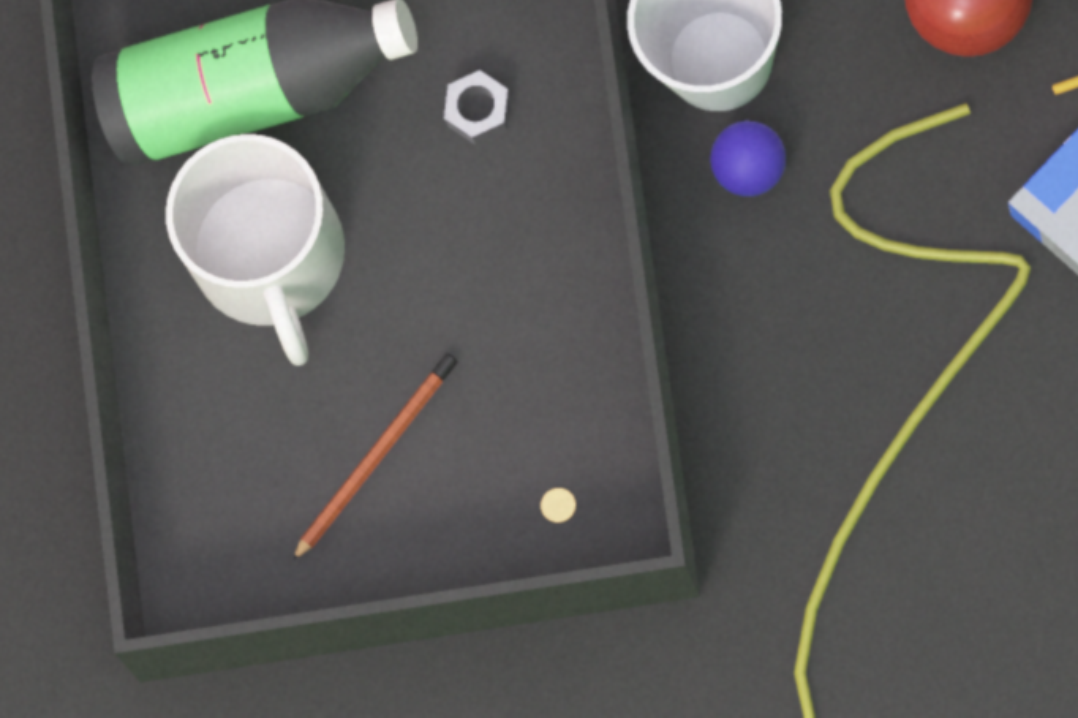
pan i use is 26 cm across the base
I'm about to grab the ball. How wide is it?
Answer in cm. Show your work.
Depth ≈ 381.2 cm
Edge pixels: (712, 158), (784, 158)
Apparent span = 784 - 712 = 72 px
Focal length ≈ 7220 px
Physical span = depth × apparent span / focal length = 381.2 × 72 / 7220 = 3.8 cm
